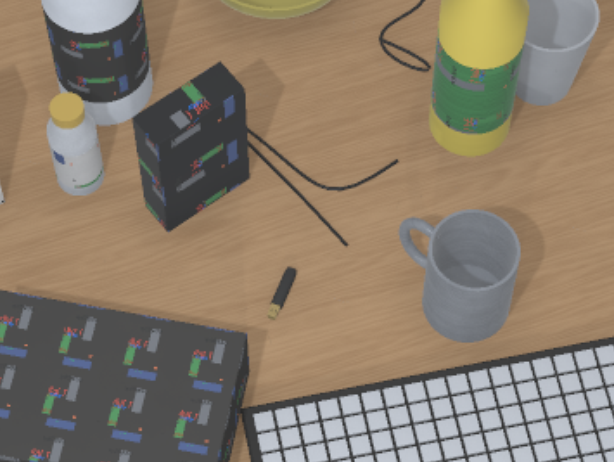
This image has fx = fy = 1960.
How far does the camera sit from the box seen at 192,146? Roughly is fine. 1.7 metres
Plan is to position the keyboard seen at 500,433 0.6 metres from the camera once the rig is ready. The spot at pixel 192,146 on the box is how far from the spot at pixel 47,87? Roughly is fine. 0.2 metres
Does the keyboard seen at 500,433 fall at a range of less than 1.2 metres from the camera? Nope
